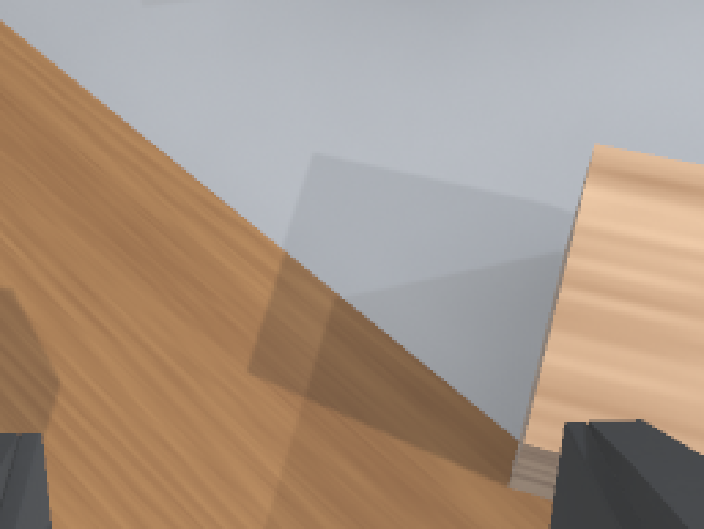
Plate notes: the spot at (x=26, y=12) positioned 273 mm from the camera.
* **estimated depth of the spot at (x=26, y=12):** 273 mm
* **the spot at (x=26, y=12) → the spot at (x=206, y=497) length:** 139 mm
